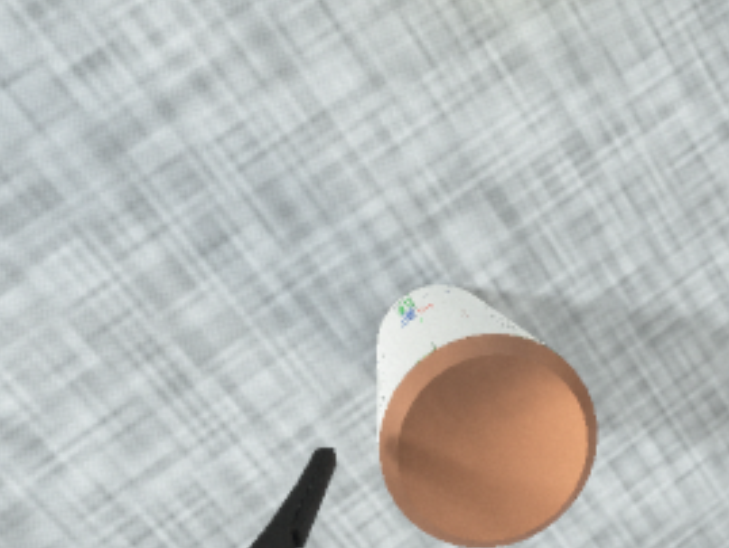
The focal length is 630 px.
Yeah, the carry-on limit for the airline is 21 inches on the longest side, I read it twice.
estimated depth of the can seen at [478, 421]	5 inches
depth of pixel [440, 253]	11 inches
